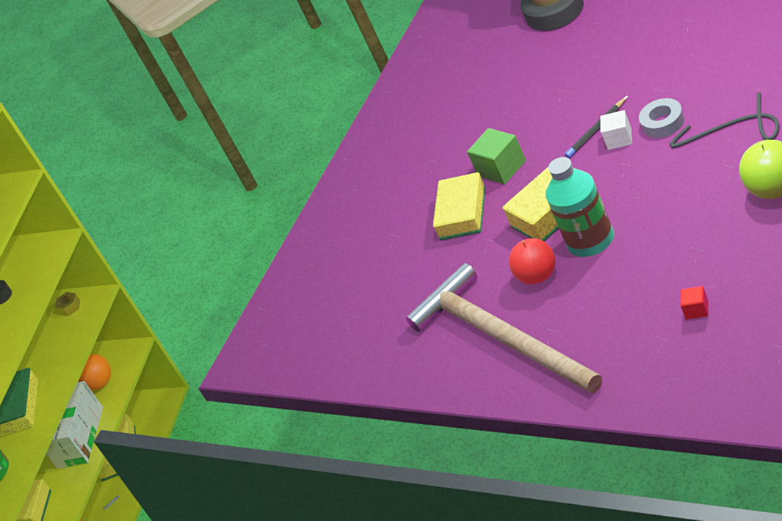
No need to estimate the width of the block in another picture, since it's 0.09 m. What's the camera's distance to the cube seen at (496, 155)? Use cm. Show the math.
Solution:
True size ≈ 7.0 cm
Edges: (478, 138), (515, 171)
Size in pixels = sqrt((515 - 478)^2 + (171 - 138)^2) = 50 px
Focal length ≈ 1820 px
Distance = focal length * true size / size in pixels = 1820 * 7.0 / 50 = 254.8 cm
